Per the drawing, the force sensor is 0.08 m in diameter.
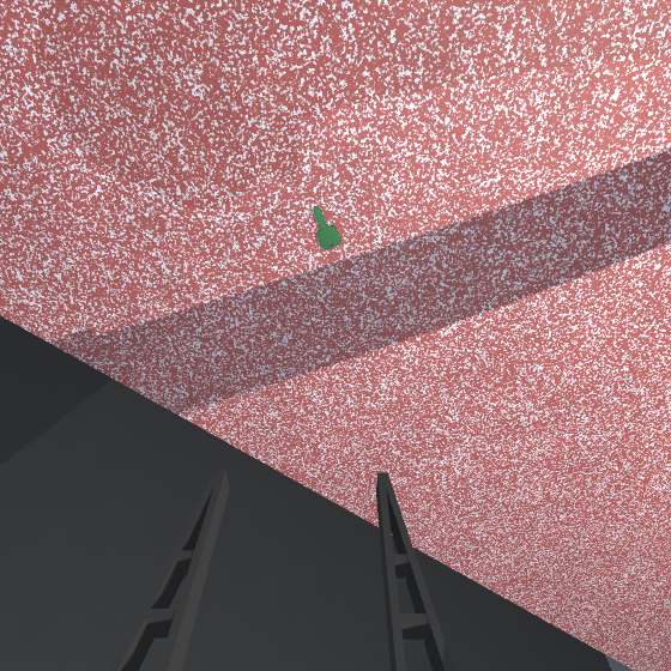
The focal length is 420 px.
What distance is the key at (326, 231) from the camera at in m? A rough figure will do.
Roughly 0.37 m from the viewpoint.
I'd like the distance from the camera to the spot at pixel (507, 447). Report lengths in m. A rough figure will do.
That's 0.51 m.
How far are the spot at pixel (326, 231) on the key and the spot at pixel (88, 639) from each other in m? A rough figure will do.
Close to 0.53 m.
